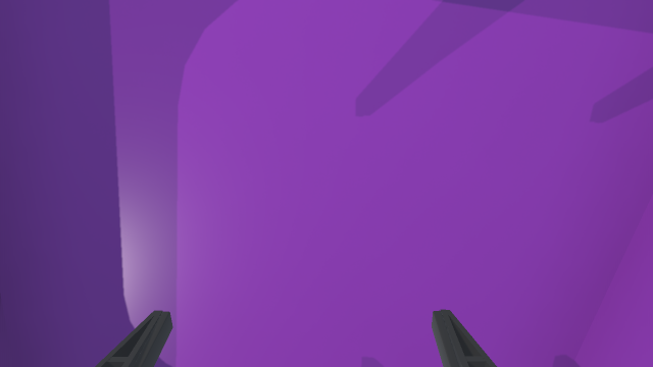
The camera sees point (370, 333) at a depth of 7 inches.
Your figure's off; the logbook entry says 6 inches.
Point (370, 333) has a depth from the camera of 6 inches.
